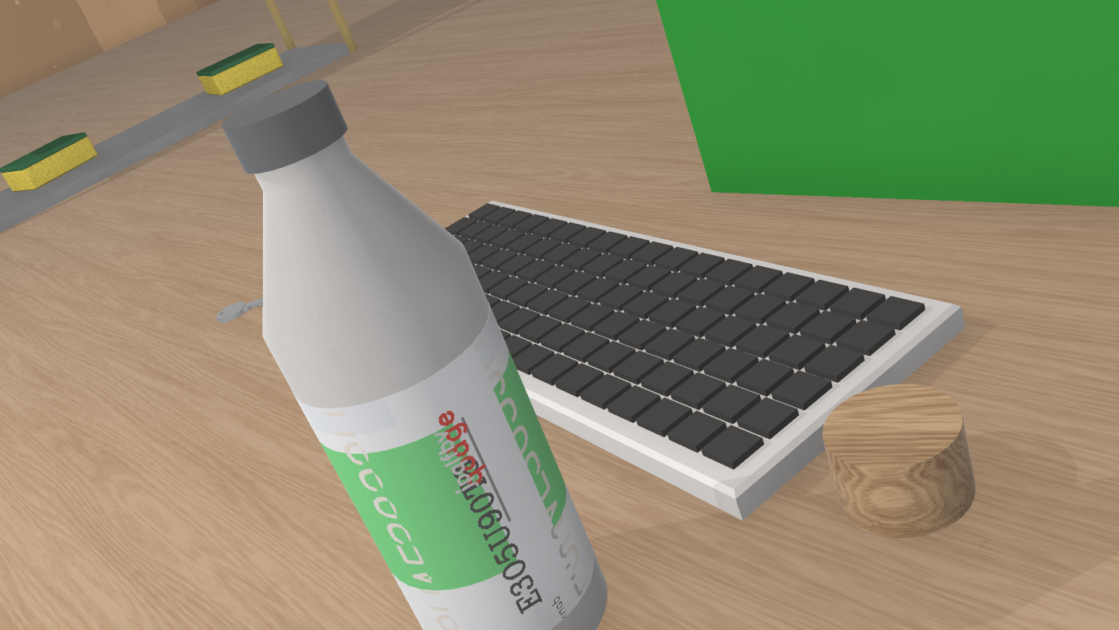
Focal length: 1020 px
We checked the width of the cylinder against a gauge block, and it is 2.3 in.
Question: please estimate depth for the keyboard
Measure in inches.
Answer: Approx. 23.9 in.

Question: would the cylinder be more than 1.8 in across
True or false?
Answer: True.

